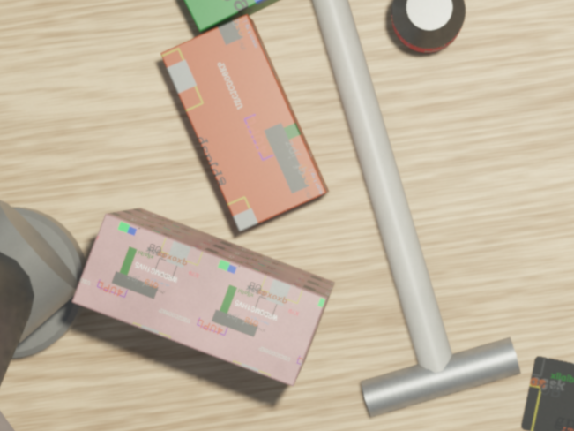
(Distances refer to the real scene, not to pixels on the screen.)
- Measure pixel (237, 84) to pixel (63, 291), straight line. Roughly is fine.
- 0.2 m
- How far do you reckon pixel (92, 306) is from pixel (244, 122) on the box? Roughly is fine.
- 0.2 m
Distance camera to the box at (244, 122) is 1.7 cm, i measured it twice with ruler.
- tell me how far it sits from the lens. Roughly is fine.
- Roughly 1.7 m. The 1.7 cm figure must have the wrong number or unit.
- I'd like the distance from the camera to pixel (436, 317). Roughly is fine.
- 1.7 m
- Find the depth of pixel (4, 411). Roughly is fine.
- 1.7 m
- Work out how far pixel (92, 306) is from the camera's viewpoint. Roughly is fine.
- 1.5 m
